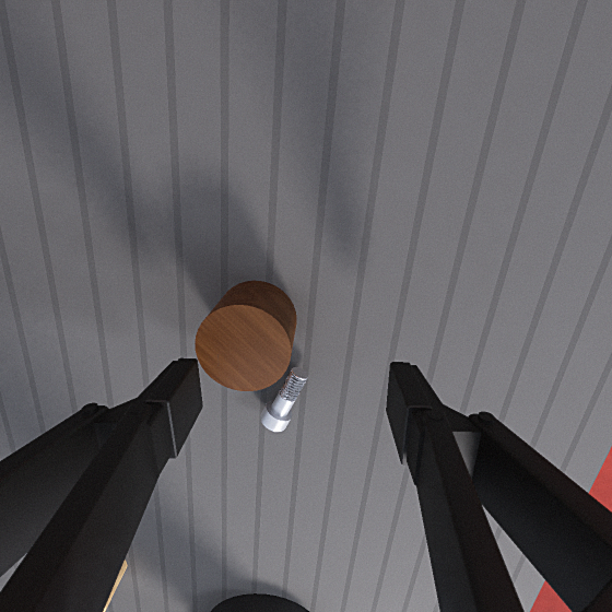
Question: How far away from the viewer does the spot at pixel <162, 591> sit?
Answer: 10.3 inches

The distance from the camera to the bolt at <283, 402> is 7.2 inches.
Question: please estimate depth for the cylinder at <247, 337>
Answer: 5.7 inches

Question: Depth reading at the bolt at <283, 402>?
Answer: 7.2 inches

